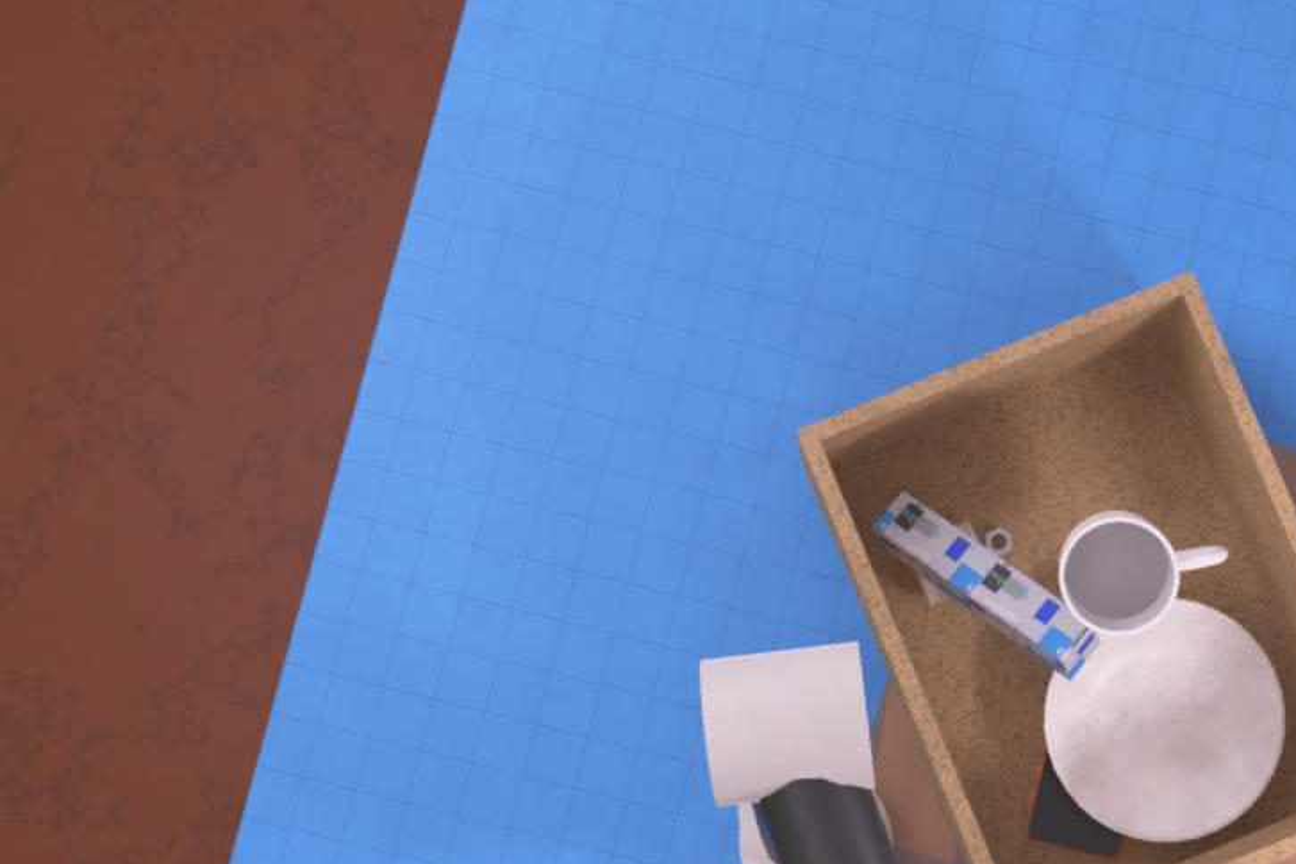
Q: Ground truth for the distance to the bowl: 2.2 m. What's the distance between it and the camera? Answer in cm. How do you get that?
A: Depth = 220.0 cm (your figure)
No estimate is needed, so the answer is 220.0 cm.
